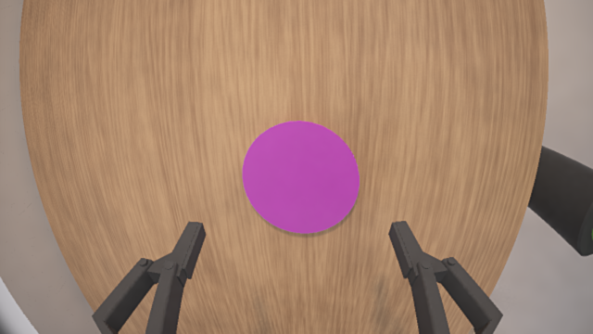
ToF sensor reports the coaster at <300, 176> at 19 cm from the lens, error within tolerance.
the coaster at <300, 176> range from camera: 19 cm.
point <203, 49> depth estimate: 18 cm.
